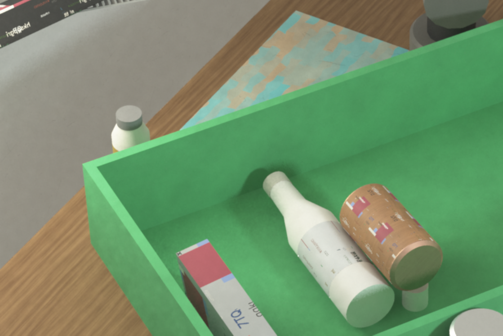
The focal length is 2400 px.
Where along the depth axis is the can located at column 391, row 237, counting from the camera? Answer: Depth: 258 cm.
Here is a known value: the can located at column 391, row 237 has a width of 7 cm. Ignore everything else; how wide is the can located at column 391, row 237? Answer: 7 cm
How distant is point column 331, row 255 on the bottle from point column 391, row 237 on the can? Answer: 9 cm
